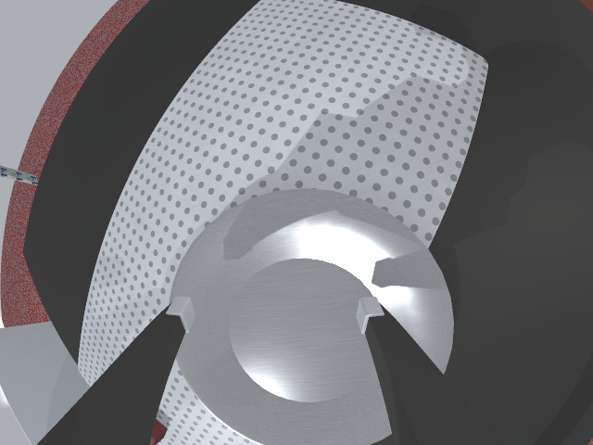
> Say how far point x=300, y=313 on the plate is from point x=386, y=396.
about 85 millimeters
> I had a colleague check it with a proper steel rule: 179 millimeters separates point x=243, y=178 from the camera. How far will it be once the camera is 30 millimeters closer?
149 millimeters
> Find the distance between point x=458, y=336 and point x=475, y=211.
about 92 millimeters
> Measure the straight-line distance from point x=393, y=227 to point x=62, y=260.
about 401 millimeters
